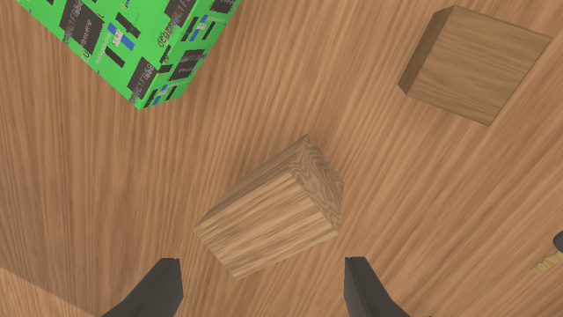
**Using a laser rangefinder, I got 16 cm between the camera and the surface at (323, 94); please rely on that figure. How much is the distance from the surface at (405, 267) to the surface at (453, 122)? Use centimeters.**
Approximately 10 cm

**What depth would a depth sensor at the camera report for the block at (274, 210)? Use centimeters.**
Approximately 13 cm

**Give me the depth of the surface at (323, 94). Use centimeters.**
16 cm

